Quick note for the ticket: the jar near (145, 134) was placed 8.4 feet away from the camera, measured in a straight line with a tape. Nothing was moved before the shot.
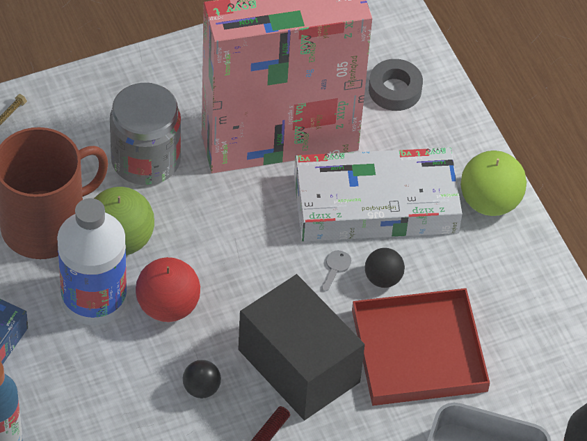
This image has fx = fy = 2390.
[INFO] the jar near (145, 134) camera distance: 8.4 feet
